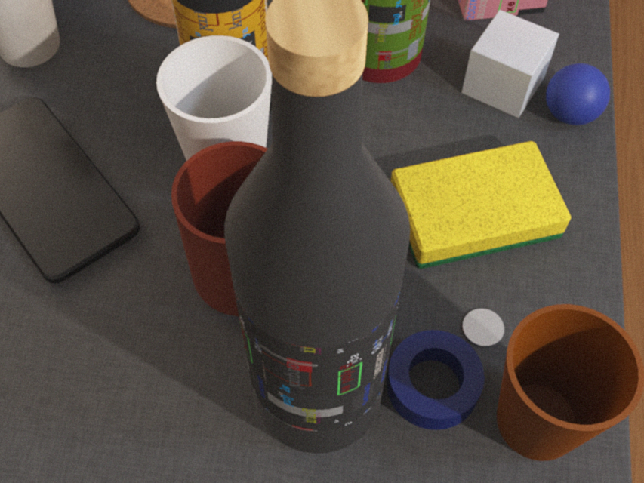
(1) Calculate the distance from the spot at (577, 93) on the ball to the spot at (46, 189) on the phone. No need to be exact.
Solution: 37 cm
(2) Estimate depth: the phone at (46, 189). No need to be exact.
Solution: I'd estimate 57 cm.
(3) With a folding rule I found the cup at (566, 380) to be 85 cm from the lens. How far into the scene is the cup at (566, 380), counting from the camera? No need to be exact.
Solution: I'll go with the given 85 cm.
